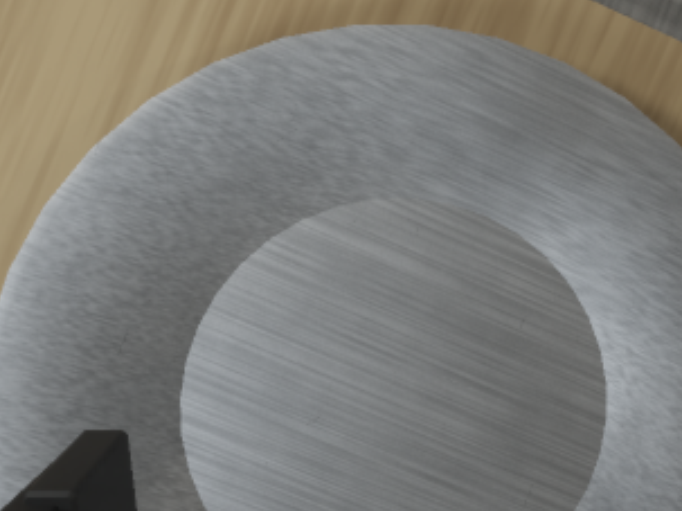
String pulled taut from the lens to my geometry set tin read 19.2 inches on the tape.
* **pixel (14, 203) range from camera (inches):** 8.1
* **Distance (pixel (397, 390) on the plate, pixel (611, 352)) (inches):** 2.2
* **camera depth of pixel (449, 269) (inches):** 7.7
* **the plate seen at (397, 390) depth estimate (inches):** 7.9
